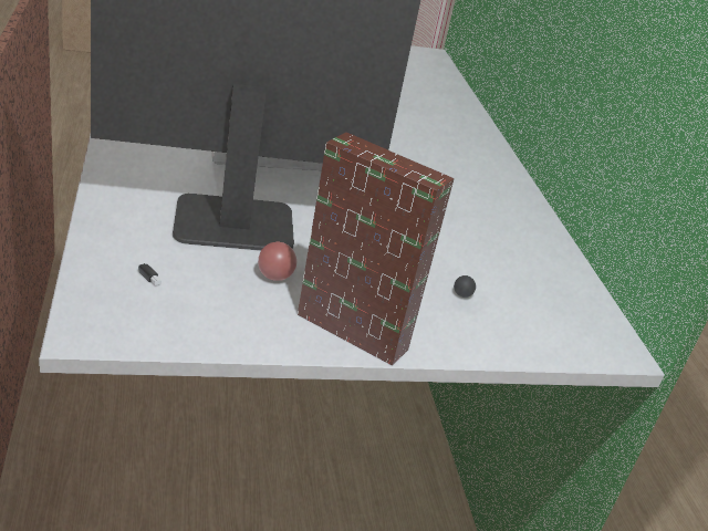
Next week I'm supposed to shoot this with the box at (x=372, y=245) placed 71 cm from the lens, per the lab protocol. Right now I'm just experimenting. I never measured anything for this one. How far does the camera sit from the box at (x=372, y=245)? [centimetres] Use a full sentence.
In camera coordinates, the box at (x=372, y=245) has a depth of 124 cm.
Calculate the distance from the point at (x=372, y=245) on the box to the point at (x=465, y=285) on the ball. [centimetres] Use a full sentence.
In the real scene, the point at (x=372, y=245) on the box and the point at (x=465, y=285) on the ball are separated by 30 cm, point to point.
